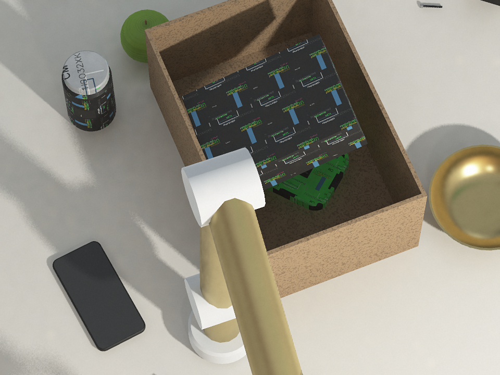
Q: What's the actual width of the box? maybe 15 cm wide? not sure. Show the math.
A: Distance from the camera ≈ 279.2 cm
Edge pixels: (203, 151), (344, 88)
Size in pixels = √((344 − 203)² + (151 − 88)²) = 154 px
Focal length ≈ 2070 px
Real size = distance from the camera × size in pixels / focal length = 279.2 × 154 / 2070 = 20.8 cm
